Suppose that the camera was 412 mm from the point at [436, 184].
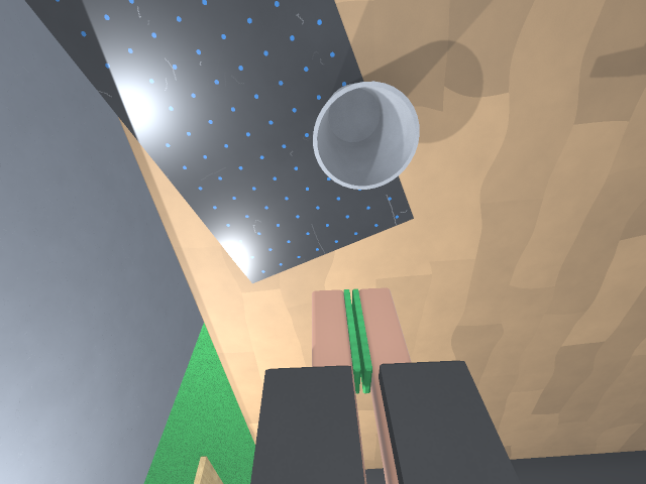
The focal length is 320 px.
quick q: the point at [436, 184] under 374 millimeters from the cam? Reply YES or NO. NO
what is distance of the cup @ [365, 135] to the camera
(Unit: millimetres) ~370 millimeters
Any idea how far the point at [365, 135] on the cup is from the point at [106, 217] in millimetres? ~797 millimeters
